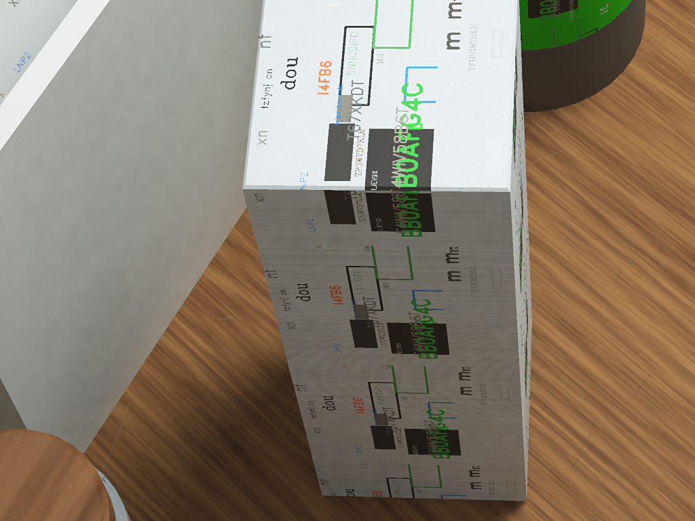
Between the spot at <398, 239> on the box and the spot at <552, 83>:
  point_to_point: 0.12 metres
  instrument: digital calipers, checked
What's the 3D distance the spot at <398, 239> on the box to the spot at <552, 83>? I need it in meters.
0.12
